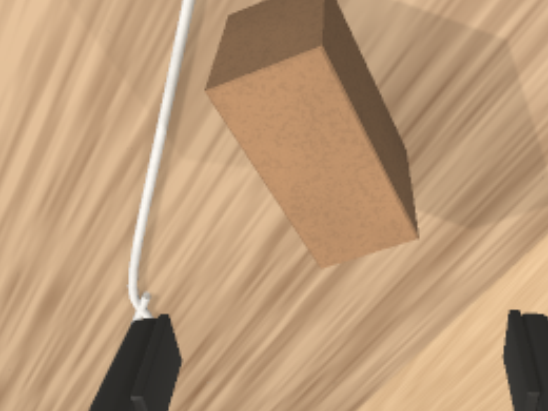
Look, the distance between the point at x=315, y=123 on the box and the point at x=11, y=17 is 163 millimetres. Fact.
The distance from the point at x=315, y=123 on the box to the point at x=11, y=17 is 163 millimetres.
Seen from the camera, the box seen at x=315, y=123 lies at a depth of 261 millimetres.
